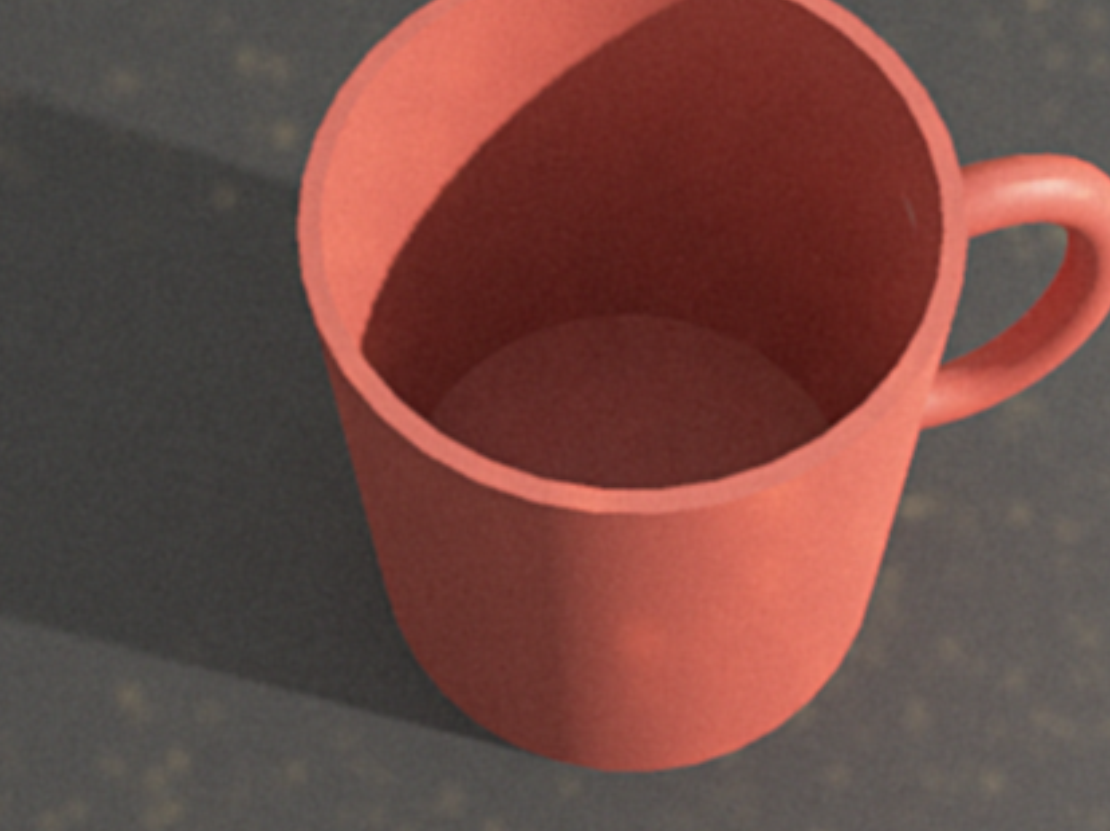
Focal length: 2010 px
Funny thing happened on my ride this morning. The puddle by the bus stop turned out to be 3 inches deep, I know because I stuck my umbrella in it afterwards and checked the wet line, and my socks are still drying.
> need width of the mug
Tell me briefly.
Roughly 4 inches.
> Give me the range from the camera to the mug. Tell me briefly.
Around 15 inches.
